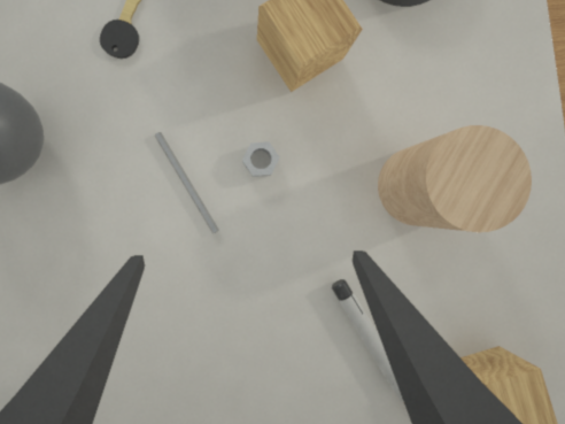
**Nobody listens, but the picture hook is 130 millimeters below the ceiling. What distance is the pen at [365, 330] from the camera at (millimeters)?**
Roughly 210 millimeters.

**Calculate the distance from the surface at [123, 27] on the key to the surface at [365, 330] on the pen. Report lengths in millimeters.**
approx 232 millimeters

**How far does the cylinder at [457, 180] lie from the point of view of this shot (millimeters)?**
164 millimeters or so.

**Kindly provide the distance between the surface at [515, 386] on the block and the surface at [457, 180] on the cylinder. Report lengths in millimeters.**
Roughly 118 millimeters.

